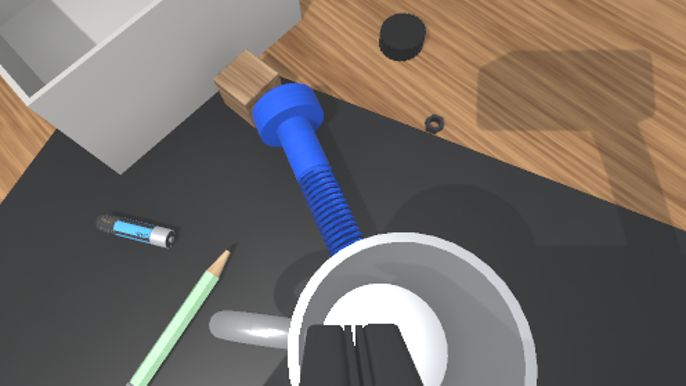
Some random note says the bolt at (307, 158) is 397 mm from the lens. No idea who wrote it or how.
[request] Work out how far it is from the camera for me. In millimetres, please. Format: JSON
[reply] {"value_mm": 212}
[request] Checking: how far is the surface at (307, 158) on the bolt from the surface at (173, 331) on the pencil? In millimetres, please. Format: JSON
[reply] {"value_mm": 113}
